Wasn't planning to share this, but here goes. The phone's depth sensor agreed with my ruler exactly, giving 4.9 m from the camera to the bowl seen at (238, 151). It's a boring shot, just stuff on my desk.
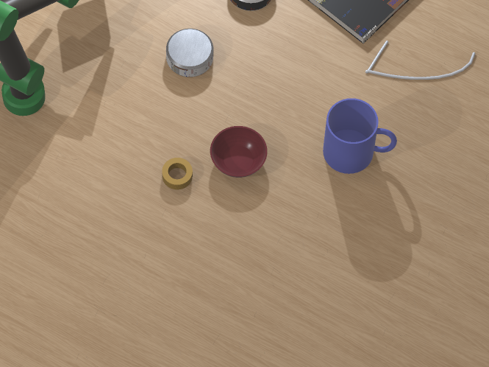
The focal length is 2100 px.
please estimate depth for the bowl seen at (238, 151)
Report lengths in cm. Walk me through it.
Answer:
Depth ≈ 490.0 cm (from the question)
So the depth is 490.0 cm.
